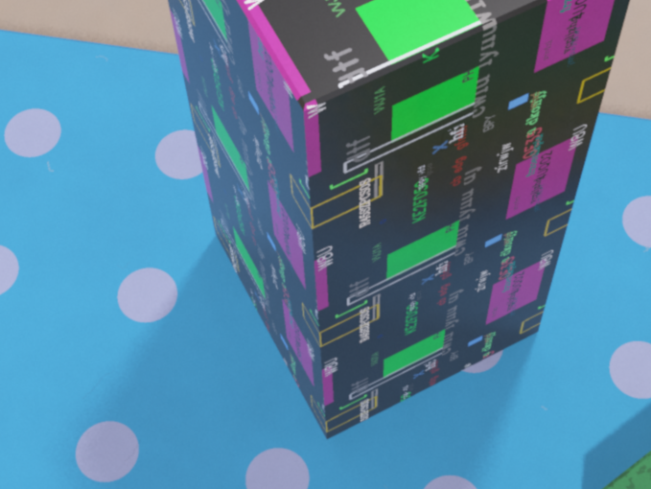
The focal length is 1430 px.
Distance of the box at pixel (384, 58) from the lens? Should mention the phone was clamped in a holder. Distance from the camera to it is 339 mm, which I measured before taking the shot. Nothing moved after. 339 mm
